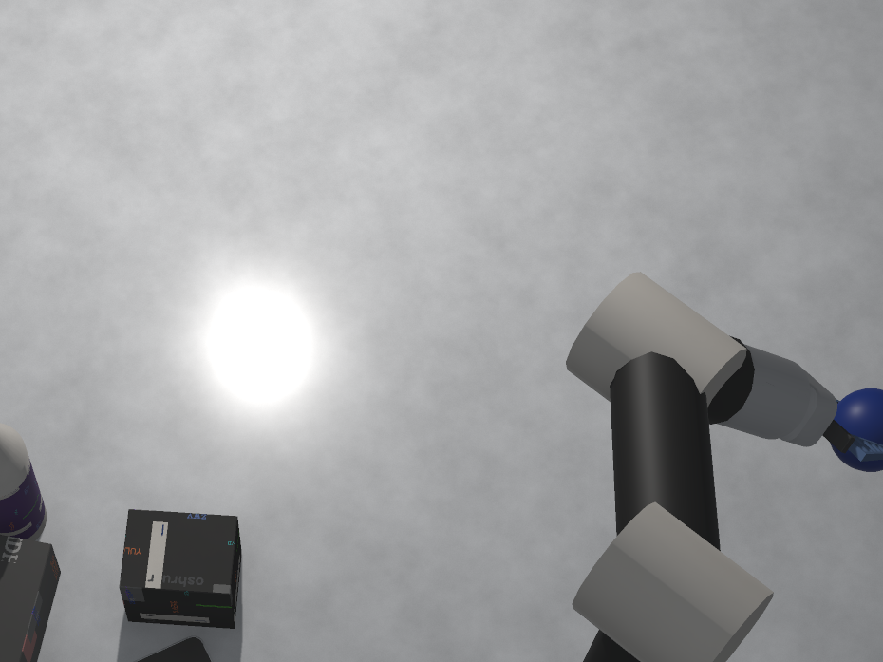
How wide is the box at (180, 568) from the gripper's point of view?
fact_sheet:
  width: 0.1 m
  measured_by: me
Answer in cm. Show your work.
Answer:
Physical span ≈ 10.0 cm (from the question)
There's nothing to calculate: the width is 10.0 cm.
